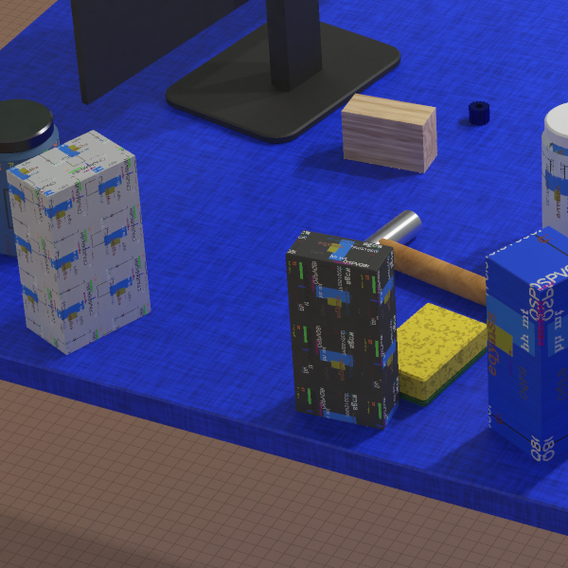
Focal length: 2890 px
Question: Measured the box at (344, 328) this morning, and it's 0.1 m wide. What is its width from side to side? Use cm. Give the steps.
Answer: Physical span ≈ 10.0 cm (given)
There's nothing to calculate: the width is 10.0 cm.
